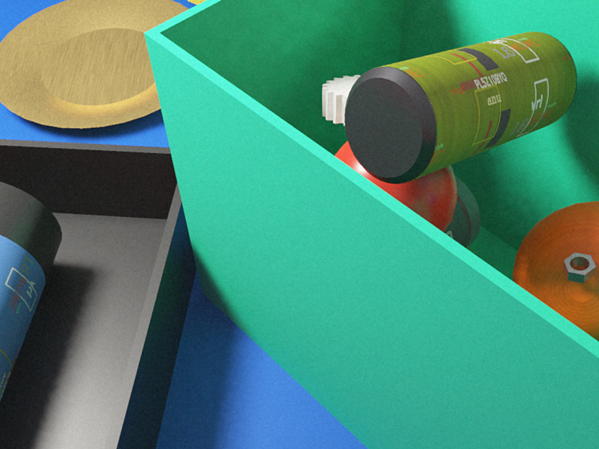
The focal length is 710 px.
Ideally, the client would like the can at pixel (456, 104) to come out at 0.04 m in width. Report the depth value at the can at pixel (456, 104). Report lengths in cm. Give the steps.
Actual size ≈ 5.1 cm
Endpoints: (441, 52), (481, 152)
Size in the image = √((481 − 441)² + (152 − 52)²) = 108 px
Distance = focal length × actual size / size in the image = 710 × 5.1 / 108 = 33.5 cm
